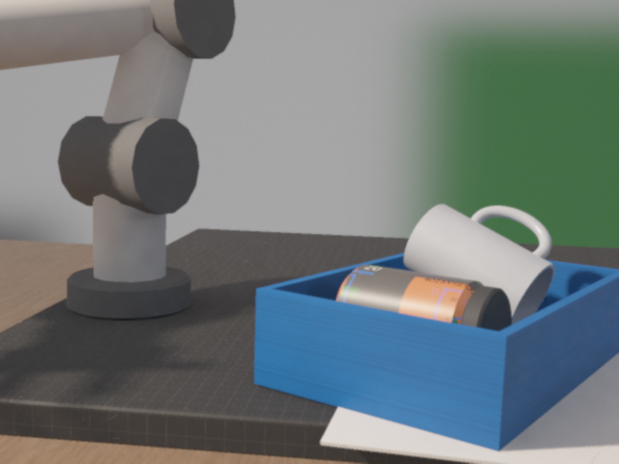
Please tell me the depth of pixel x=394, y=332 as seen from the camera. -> about 53.7 cm
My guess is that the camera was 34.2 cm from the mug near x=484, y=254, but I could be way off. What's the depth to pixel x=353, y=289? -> about 62.6 cm
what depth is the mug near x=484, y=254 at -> about 65 cm
